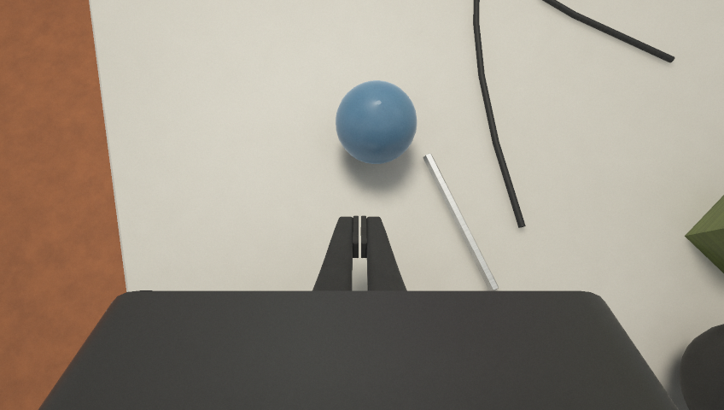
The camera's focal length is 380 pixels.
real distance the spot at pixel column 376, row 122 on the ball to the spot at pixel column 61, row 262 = 50.5 inches
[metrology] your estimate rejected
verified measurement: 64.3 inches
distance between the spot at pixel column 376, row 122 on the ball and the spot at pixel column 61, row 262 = 64.3 inches
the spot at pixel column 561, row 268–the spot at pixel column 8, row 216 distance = 73.6 inches
